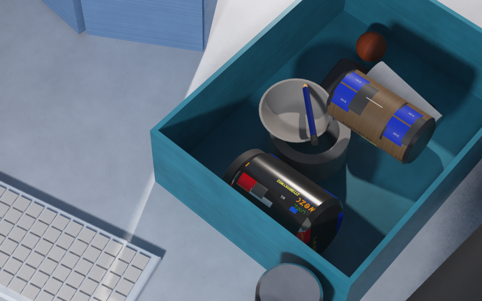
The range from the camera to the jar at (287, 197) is 106.8 cm.
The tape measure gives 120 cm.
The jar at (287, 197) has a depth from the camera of 120 cm.
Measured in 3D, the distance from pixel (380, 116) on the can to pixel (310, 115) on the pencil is 10.6 cm.
